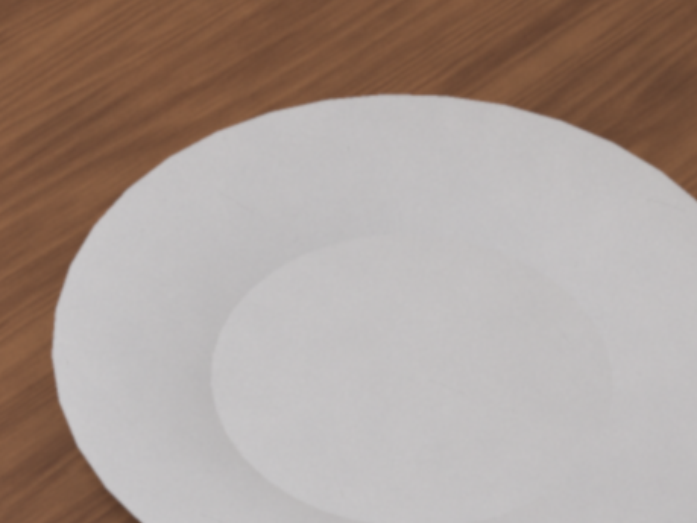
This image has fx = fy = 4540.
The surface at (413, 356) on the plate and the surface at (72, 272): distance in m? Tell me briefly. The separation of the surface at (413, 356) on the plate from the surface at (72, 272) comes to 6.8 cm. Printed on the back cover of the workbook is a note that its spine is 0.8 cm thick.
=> That's given as 0.068 m.
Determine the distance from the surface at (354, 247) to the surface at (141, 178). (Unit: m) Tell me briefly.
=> I get 0.044 m.
